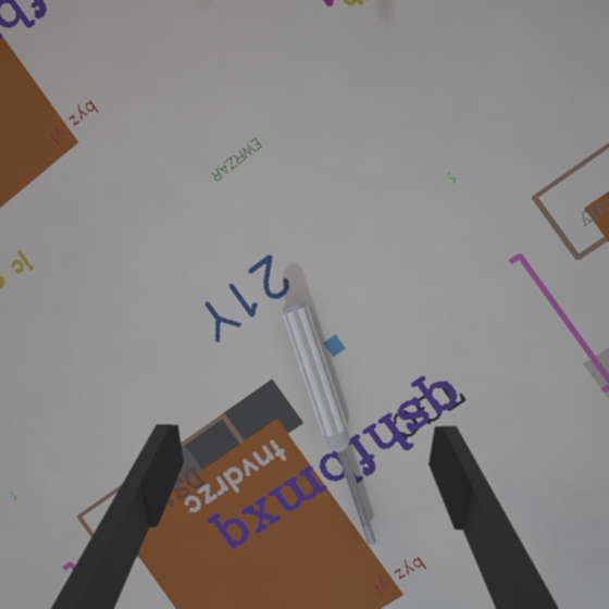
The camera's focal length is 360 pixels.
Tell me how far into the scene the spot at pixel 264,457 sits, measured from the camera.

Around 193mm

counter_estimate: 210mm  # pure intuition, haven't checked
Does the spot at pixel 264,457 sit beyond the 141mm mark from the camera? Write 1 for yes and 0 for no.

1

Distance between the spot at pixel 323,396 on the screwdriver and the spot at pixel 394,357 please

Around 41mm

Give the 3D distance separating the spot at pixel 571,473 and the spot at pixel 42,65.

Around 340mm

